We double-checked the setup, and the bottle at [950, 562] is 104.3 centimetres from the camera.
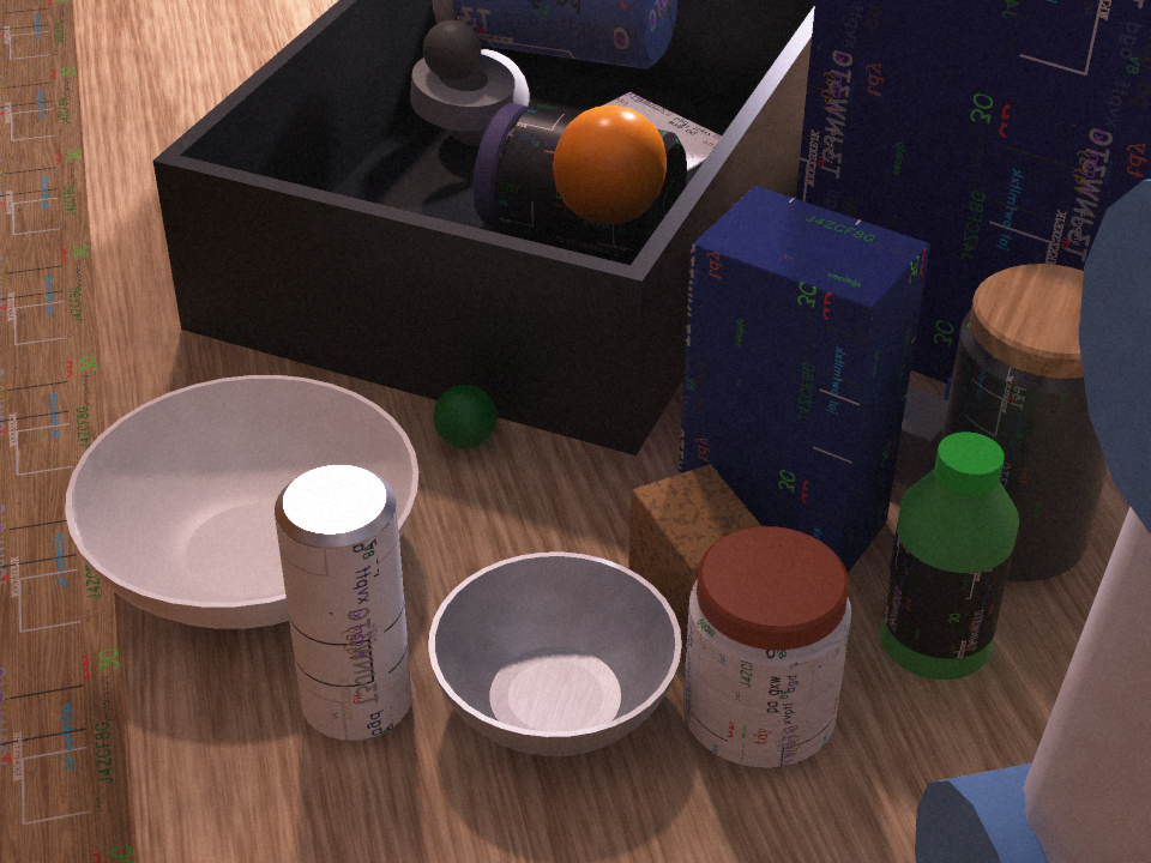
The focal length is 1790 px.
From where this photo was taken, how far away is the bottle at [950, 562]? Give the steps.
Depth = 104.3 cm (your figure)
No estimate is needed, so the answer is 104.3 cm.
